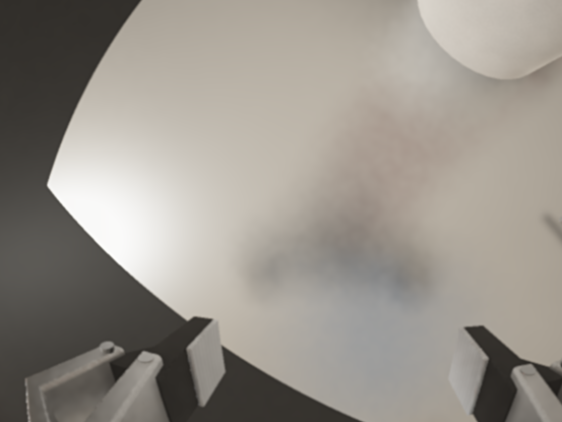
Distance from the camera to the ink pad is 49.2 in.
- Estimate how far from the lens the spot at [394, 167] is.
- ~4.9 in
